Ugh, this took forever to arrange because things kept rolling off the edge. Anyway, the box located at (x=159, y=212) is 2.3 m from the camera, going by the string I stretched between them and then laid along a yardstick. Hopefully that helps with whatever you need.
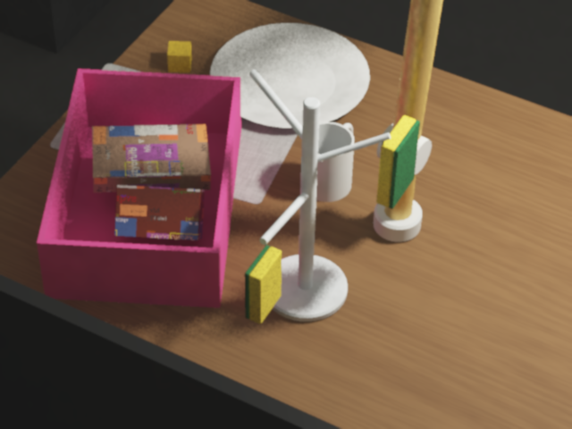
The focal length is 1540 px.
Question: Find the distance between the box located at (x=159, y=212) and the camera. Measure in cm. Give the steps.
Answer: Distance from the camera ≈ 230.0 cm (given)
No estimate is needed, so the answer is 230.0 cm.
